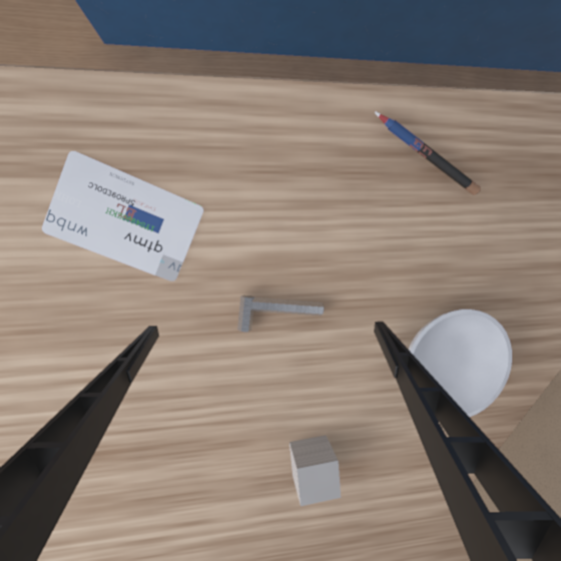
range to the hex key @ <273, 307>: 0.23 metres.
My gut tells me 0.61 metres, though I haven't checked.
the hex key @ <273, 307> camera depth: 0.23 metres.
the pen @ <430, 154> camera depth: 0.23 metres.
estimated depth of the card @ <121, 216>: 0.21 metres.
